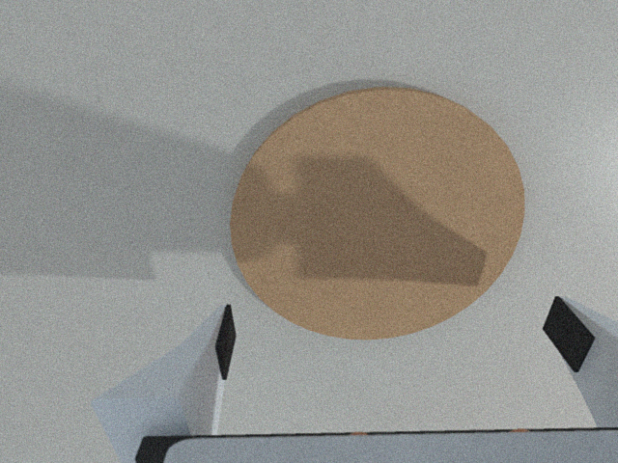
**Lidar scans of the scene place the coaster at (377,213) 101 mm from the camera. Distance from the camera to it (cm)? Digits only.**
10.1

